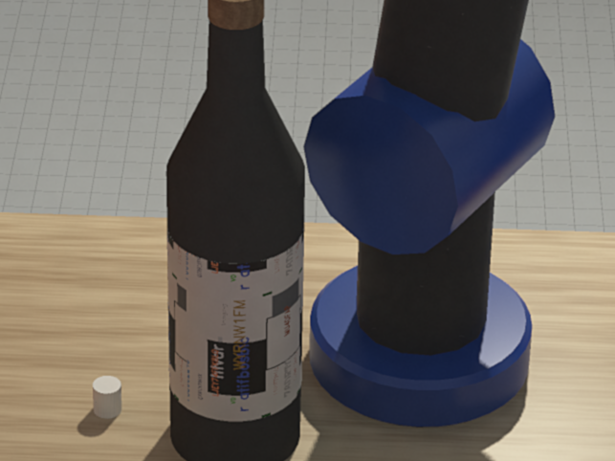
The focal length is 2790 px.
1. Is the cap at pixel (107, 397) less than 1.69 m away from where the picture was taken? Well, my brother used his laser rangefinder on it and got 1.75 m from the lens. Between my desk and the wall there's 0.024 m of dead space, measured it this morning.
no
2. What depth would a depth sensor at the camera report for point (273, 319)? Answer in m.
1.66 m
